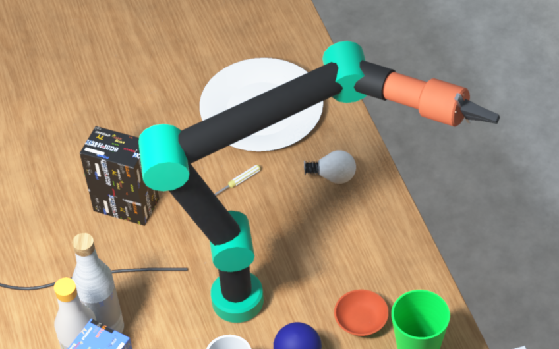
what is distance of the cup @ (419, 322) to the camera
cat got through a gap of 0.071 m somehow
2.14 m
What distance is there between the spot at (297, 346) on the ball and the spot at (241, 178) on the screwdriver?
0.38 m
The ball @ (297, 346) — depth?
2.09 m
